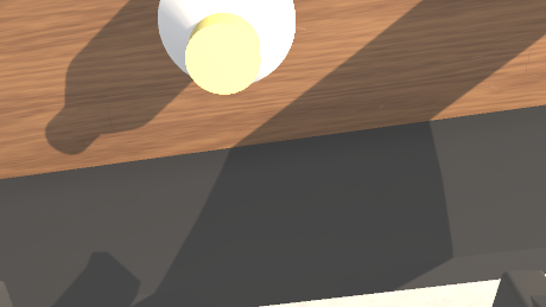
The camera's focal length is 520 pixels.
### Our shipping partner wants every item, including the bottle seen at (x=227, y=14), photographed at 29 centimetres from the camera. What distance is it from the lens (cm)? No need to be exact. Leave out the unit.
21

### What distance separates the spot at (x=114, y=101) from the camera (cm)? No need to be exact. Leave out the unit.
37

